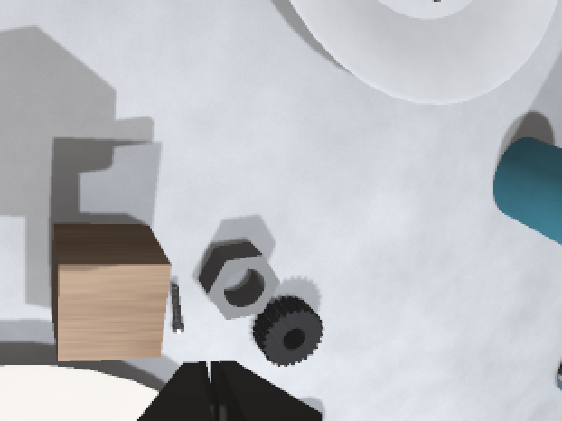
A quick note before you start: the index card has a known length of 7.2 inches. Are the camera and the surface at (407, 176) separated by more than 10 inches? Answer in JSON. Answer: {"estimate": true}
